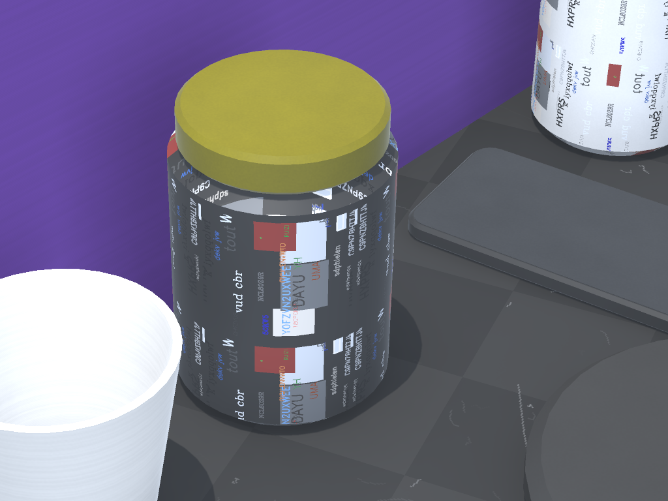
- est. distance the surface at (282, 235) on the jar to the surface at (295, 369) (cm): 5.8
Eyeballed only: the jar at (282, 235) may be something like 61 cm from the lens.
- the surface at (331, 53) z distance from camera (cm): 70.8
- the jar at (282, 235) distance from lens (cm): 58.7
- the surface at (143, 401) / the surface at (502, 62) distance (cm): 33.7
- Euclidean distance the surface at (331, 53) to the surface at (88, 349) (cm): 17.7
